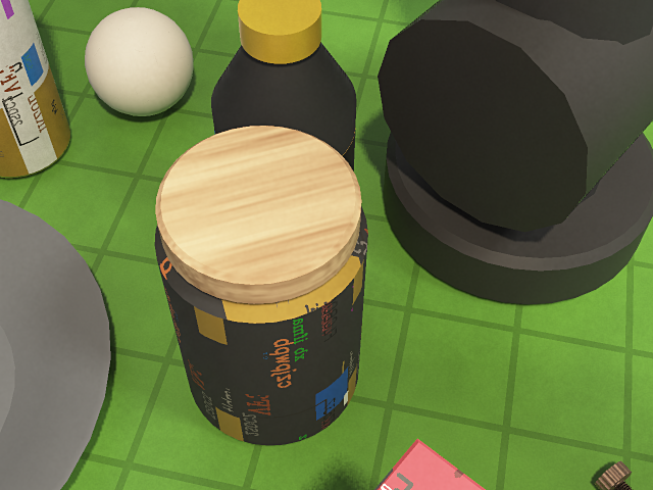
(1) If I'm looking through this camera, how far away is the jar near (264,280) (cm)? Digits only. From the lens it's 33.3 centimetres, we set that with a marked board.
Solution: 33.3
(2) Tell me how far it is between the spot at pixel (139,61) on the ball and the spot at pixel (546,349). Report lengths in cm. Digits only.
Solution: 29.6
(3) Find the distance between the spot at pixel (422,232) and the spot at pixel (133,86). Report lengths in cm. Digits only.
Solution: 20.3
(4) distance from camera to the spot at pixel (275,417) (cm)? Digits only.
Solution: 41.7
